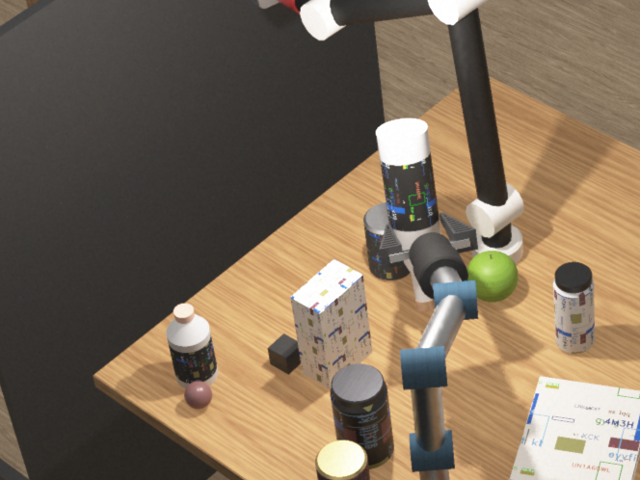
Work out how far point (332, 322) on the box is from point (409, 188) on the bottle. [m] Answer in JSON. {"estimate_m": 0.23}
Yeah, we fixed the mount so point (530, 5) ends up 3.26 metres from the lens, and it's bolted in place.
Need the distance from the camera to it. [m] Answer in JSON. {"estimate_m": 3.26}
